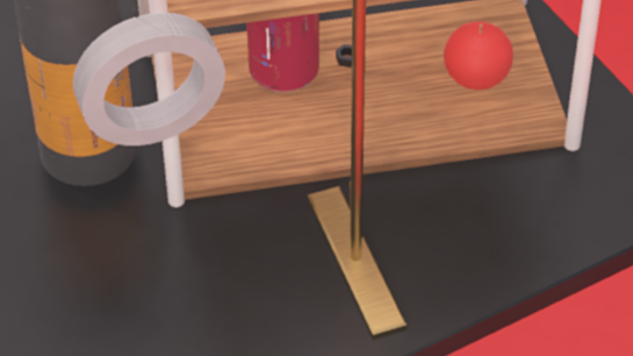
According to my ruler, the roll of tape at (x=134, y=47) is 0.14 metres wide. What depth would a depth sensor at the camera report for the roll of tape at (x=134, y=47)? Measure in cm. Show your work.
Actual size ≈ 14.0 cm, as given
Edge pixels: (81, 112), (214, 45)
Size in the image = √((214 − 81)² + (112 − 45)²) = 149 px
Focal length ≈ 1890 px
Depth = focal length × actual size / size in the image = 1890 × 14.0 / 149 = 177.6 cm
